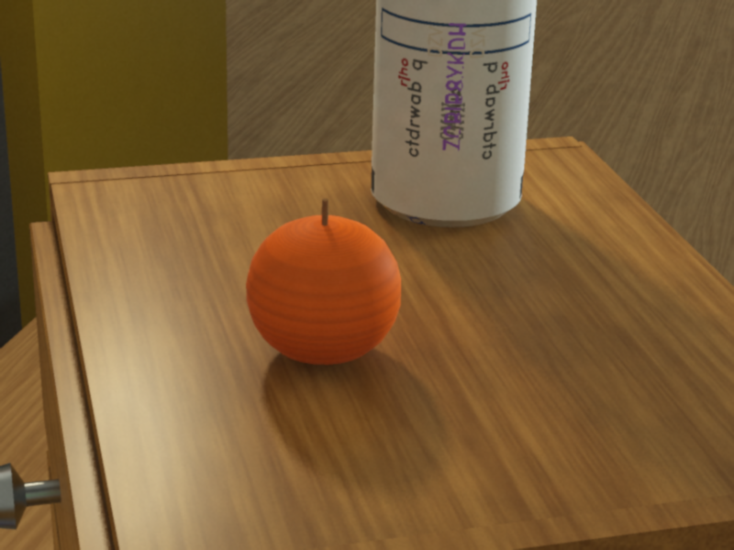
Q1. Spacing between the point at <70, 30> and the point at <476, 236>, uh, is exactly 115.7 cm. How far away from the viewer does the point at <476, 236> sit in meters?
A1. Relative to the camera, the point at <476, 236> sits at a depth of 0.717 m.

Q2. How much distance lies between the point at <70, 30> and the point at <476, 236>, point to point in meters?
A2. The Euclidean distance from the point at <70, 30> to the point at <476, 236> measures 1.157 m.

